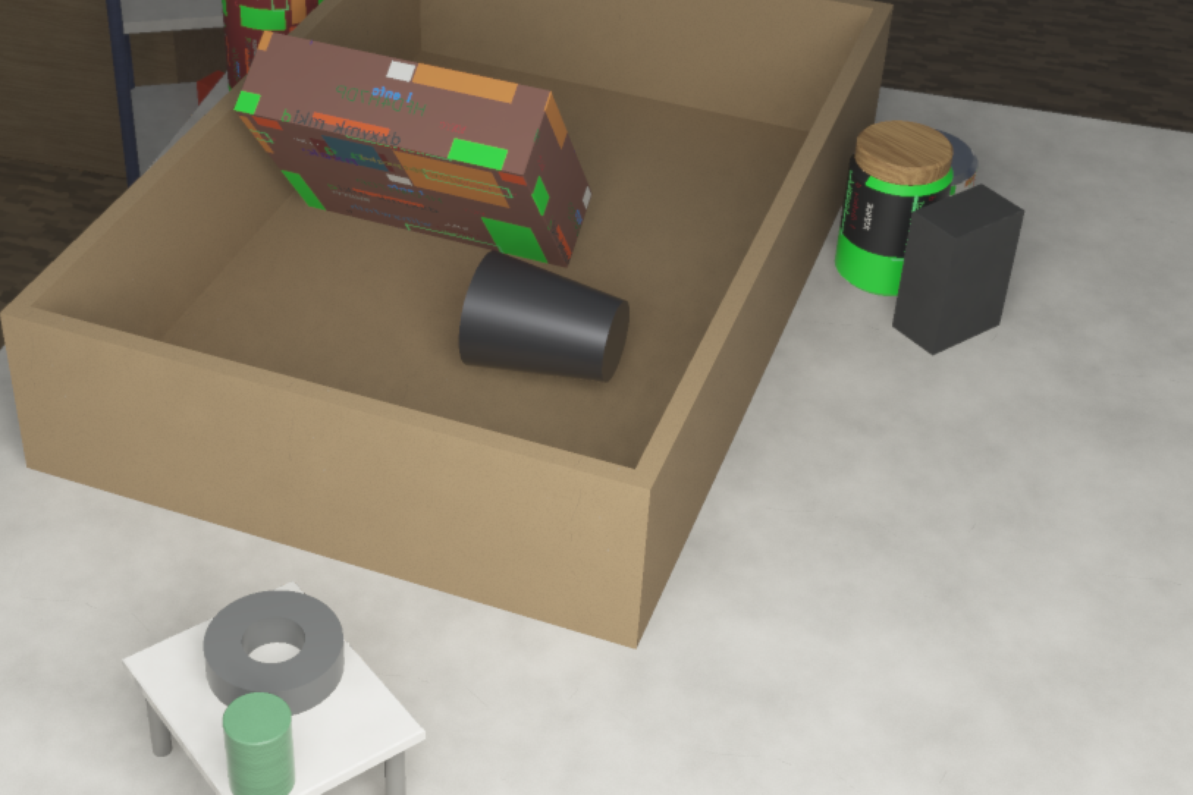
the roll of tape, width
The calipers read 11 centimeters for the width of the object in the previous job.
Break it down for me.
Distance from the camera ≈ 94.6 cm
Opposite edges: (204, 641), (344, 660)
Size in the image = √((344 - 204)² + (660 - 641)²) = 141 px
Focal length ≈ 1890 px
Actual size = distance from the camera × size in the image / focal length = 94.6 × 141 / 1890 = 7.1 cm
